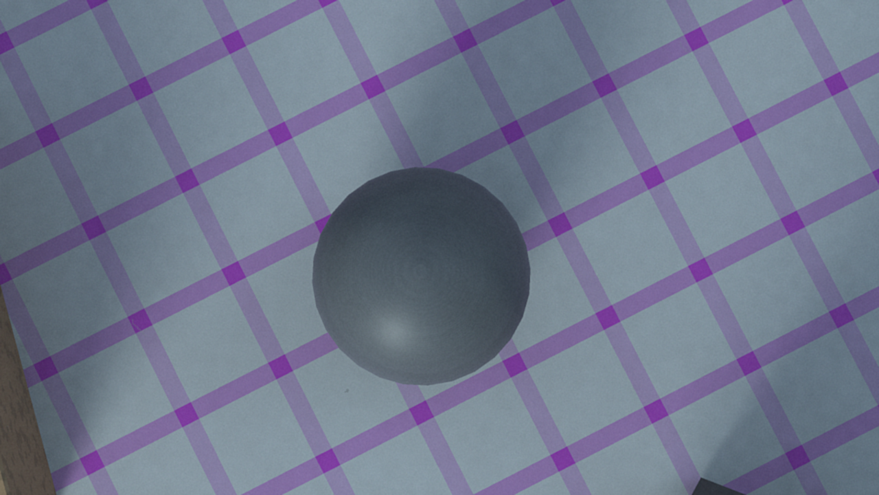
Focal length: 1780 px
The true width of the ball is 5.5 cm.
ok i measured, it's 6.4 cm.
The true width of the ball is 6.4 cm.
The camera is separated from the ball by 50.3 cm.
